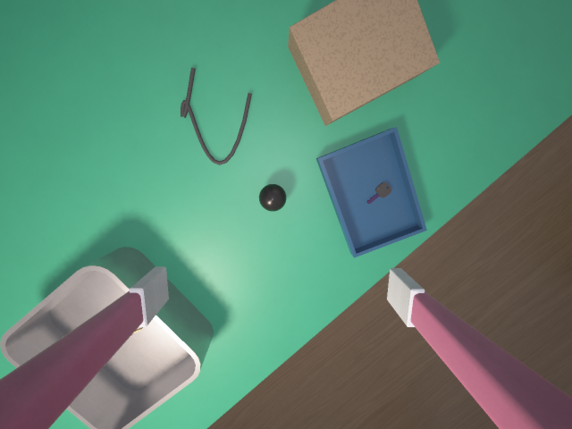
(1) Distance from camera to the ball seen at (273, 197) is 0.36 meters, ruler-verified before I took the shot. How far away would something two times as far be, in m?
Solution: That comes to 0.72 meters.
